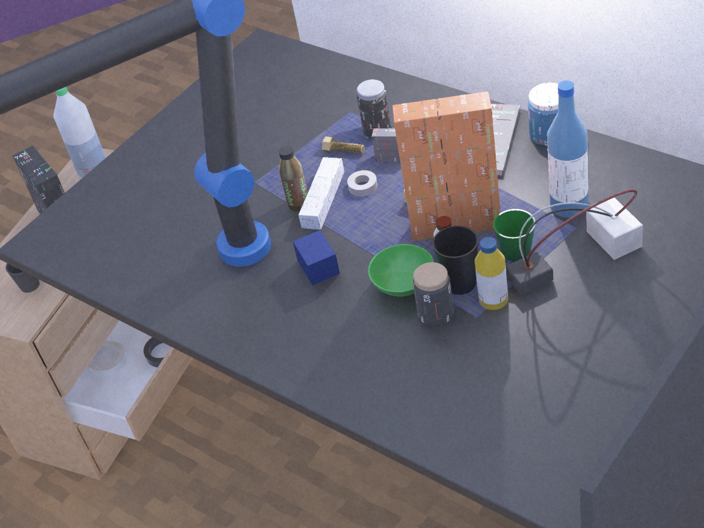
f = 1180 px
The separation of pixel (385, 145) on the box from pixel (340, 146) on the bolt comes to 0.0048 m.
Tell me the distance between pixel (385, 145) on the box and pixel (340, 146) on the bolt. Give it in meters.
I think there's been a mix-up: it looks like 0.12 m, not 0.0048 m.
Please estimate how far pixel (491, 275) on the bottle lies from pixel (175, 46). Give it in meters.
2.87 m
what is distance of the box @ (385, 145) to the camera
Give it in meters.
2.54 m
